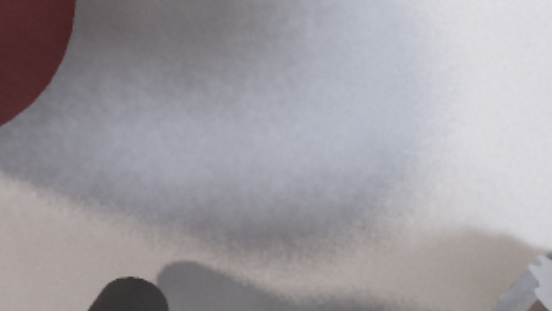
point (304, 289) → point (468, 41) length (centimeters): 4.8
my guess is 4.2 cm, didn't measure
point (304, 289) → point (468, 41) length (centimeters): 4.8
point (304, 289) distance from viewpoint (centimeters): 11.5
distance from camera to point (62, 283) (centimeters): 12.1
